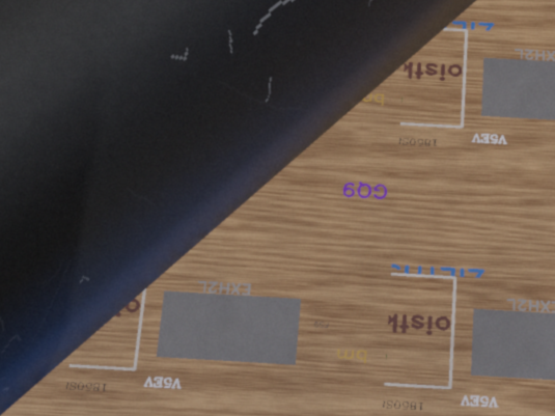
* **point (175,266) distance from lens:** 1669 mm
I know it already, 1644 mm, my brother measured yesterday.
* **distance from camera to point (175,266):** 1644 mm
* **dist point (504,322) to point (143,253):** 1283 mm
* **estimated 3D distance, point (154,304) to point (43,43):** 1307 mm
